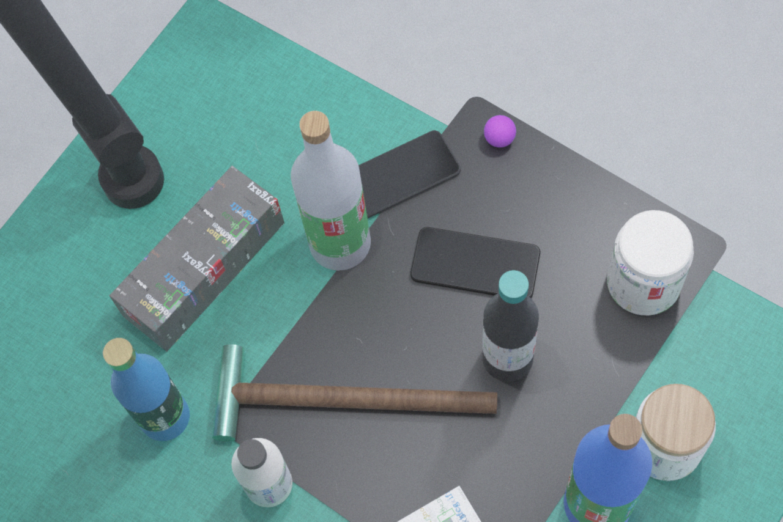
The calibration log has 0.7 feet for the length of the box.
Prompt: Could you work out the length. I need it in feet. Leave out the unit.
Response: 0.7

